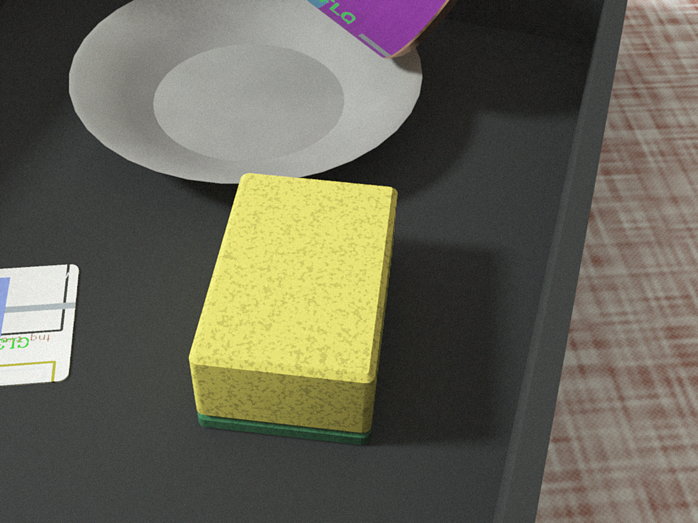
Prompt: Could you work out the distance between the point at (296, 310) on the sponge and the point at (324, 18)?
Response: Around 7.9 inches.

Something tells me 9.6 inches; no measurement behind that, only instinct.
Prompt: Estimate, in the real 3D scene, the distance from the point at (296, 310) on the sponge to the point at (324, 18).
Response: Around 7.9 inches.

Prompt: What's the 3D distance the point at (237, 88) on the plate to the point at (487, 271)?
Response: Around 5.8 inches.

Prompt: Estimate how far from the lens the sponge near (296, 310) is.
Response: Around 12 inches.

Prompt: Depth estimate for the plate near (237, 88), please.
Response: Around 17.2 inches.

